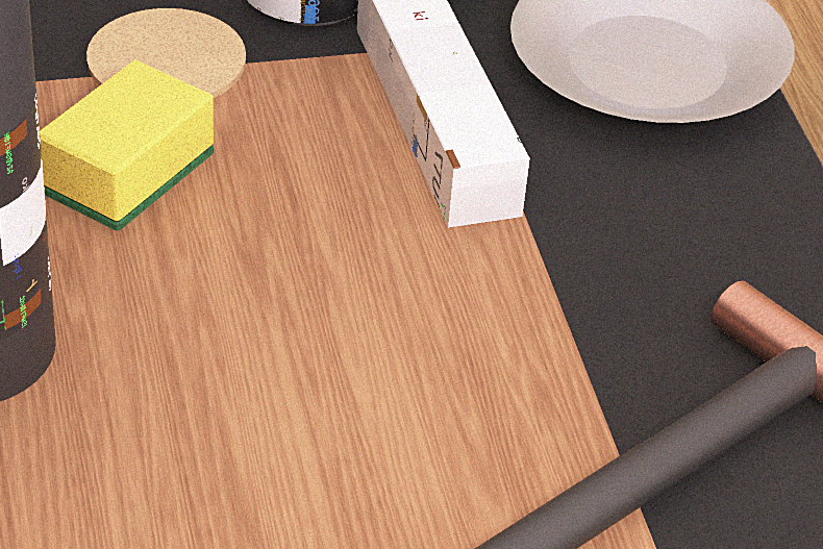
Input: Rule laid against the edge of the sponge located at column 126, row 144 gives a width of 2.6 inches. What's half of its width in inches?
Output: 1.3 inches.
